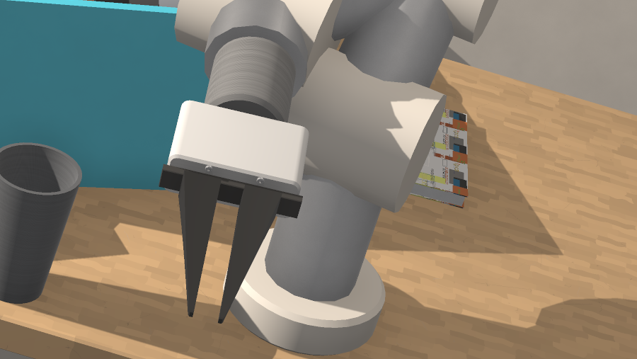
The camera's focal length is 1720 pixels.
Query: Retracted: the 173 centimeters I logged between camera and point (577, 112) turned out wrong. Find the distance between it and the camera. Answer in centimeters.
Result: 177
